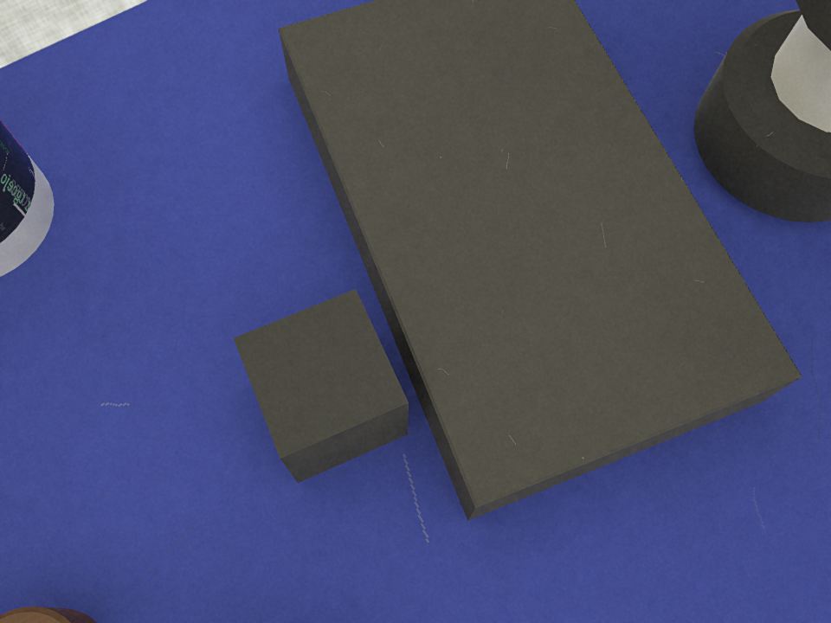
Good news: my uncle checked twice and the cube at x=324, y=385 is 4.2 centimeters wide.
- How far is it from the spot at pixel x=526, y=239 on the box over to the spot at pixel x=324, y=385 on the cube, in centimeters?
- 9 centimeters
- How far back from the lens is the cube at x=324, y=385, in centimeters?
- 24 centimeters
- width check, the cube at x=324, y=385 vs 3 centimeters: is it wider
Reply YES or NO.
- YES
